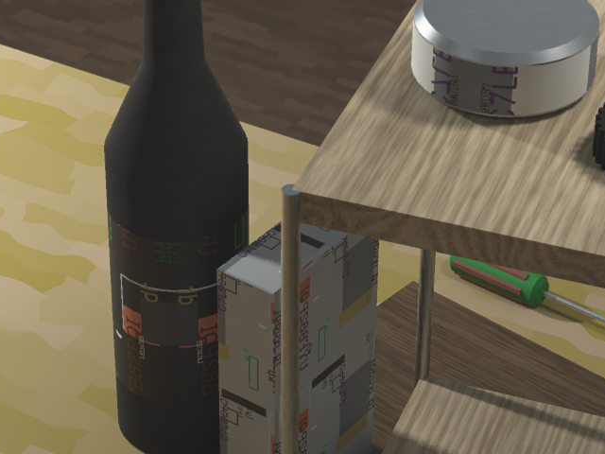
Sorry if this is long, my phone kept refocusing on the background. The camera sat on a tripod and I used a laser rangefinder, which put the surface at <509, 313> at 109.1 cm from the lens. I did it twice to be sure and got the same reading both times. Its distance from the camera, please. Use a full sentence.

The surface at <509, 313> sits 109.1 cm from the camera.

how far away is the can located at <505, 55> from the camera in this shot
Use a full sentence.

The distance between the lens and the can located at <505, 55> is 78.8 cm.

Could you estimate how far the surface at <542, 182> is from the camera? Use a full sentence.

The camera sees the surface at <542, 182> at a depth of 77.1 cm.

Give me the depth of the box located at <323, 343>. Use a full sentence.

Relative to the camera, the box located at <323, 343> sits at a depth of 92.7 cm.

